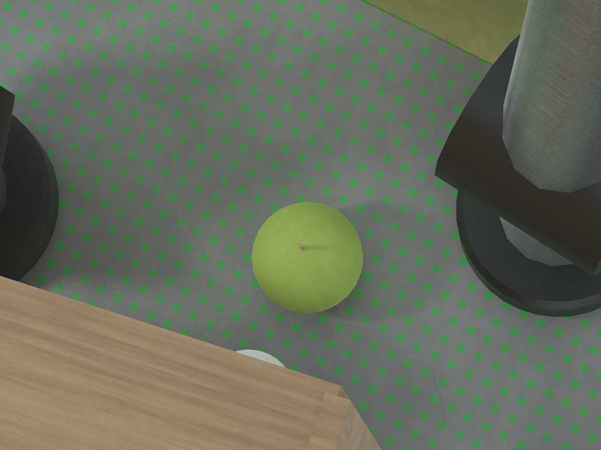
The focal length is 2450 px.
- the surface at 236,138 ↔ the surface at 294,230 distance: 9.8 cm
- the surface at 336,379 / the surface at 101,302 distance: 14.7 cm
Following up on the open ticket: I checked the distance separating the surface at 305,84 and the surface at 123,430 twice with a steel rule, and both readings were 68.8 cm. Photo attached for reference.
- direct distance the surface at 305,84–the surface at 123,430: 68.8 cm
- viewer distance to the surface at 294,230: 138.5 cm
